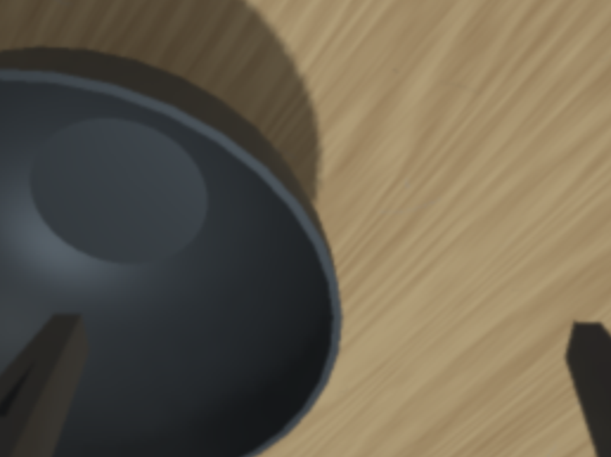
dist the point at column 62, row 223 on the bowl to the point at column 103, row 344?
5.7 cm.
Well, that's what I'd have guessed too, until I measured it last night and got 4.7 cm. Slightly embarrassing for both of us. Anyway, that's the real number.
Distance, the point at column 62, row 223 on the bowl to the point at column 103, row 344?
4.7 cm.
